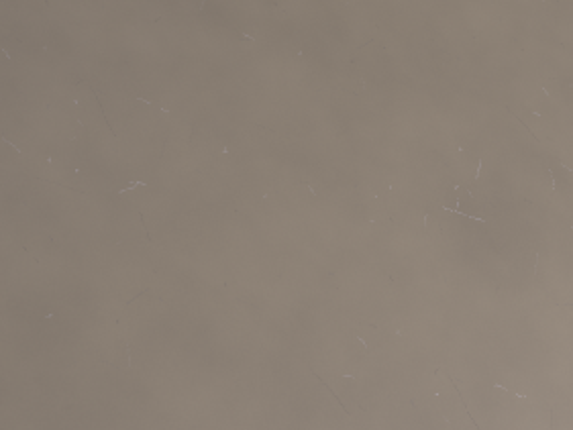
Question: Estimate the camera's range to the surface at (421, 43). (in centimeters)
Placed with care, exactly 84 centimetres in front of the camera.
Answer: 84 centimeters

